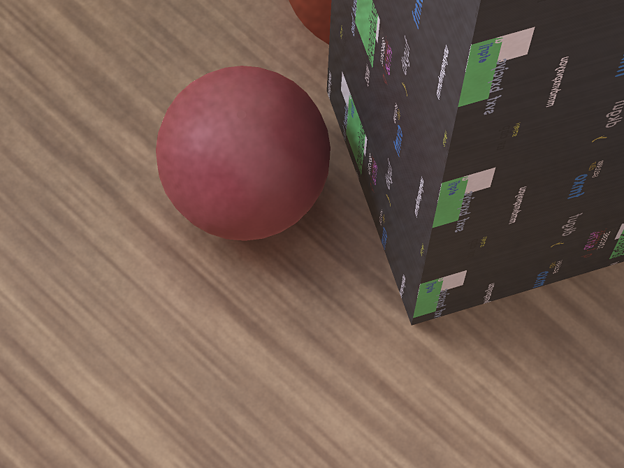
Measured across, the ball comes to 4 cm.
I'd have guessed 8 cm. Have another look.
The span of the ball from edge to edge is 4 cm.
